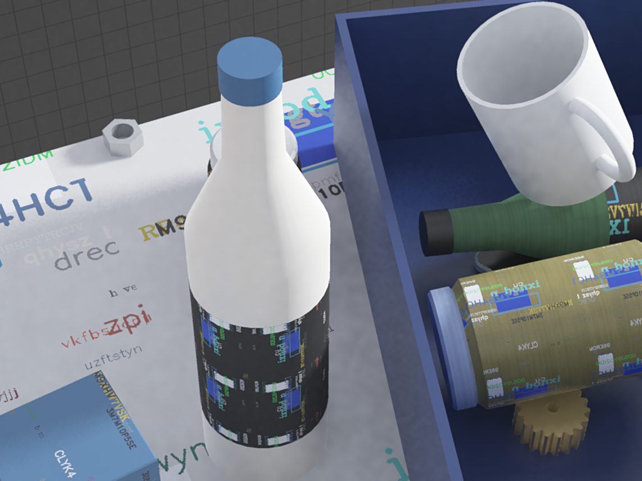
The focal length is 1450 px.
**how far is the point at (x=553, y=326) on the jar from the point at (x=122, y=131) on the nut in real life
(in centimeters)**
39

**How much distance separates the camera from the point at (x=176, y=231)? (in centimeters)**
100.5

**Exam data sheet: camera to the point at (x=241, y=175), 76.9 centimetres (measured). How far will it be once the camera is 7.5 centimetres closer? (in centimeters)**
69.4

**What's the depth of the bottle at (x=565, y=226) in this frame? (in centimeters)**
101.4

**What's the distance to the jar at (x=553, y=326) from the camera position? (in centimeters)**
90.2

